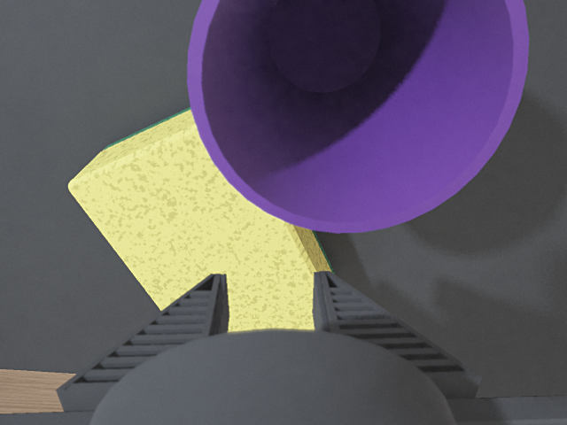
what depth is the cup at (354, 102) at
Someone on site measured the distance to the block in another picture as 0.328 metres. 0.165 metres.
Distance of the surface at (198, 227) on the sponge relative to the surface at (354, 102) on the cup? 0.077 metres.
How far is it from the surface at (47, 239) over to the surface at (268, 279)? 0.122 metres.
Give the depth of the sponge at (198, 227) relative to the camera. 0.17 metres.
